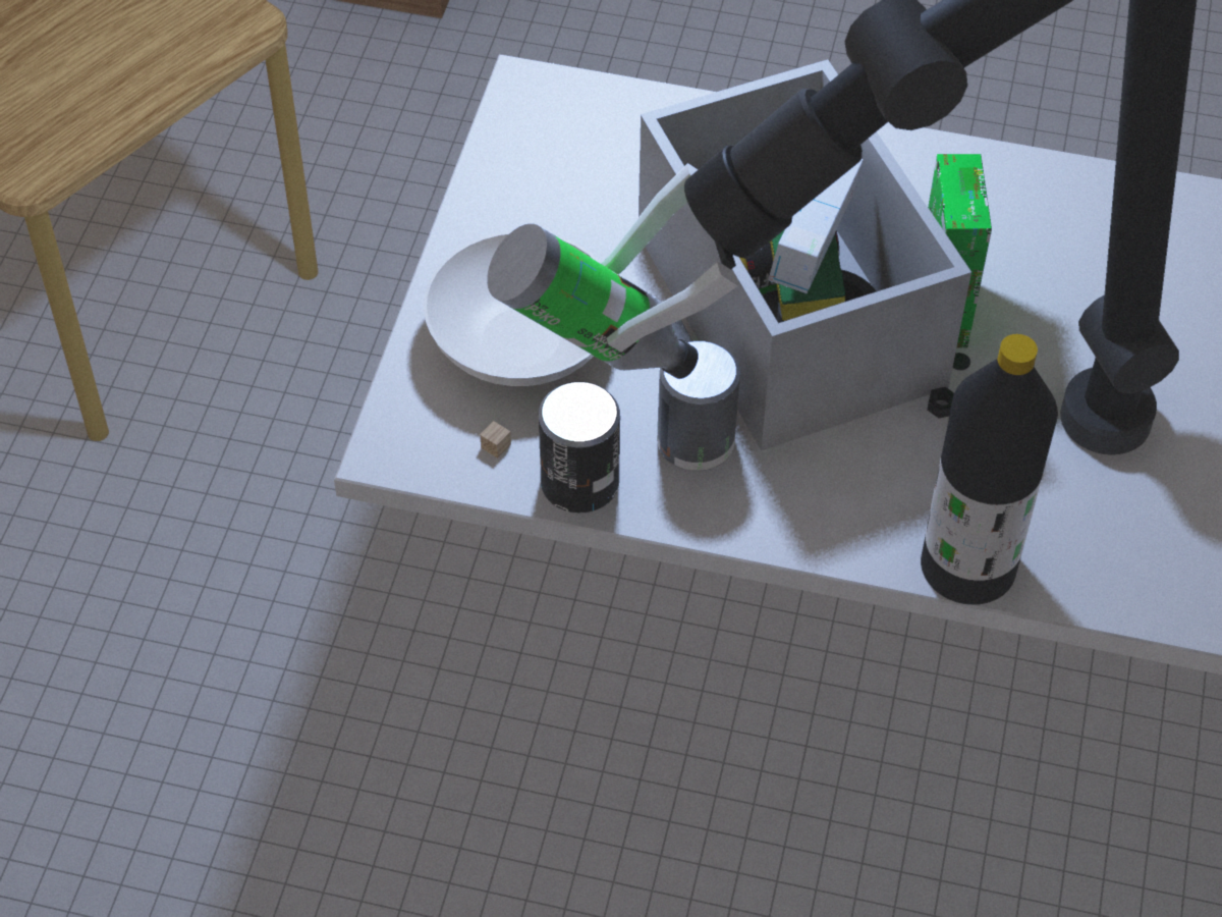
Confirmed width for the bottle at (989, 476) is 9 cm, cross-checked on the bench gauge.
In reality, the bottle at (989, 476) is 9 cm wide.
